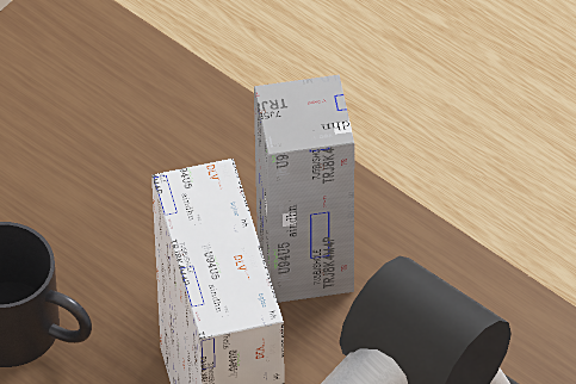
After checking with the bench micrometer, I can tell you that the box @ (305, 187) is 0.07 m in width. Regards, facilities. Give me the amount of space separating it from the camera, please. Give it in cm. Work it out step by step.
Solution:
Real size = 7.0 cm, as given
Endpoints: (257, 190), (353, 187)
Size in the image = √((353 − 257)² + (190 − 187)²) = 96 px
Focal length ≈ 4870 px
Depth = focal length × real size ÷ size in the image = 4870 × 7.0 ÷ 96 = 355.1 cm
